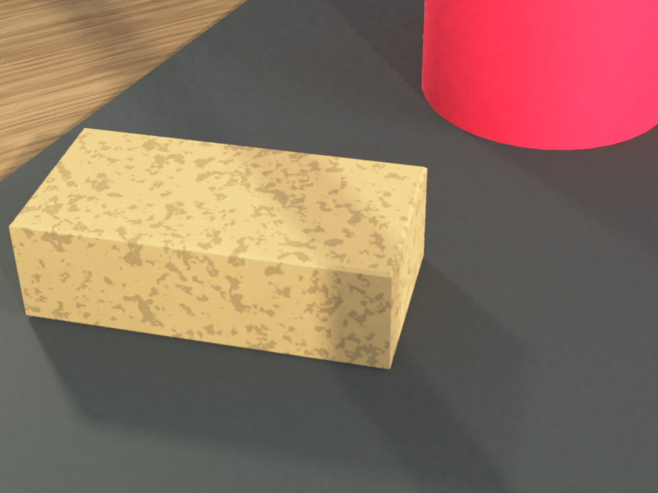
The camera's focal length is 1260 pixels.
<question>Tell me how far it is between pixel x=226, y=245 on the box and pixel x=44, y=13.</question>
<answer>214 mm</answer>
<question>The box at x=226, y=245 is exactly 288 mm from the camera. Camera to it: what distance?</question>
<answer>288 mm</answer>
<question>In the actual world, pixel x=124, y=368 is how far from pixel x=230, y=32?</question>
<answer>177 mm</answer>
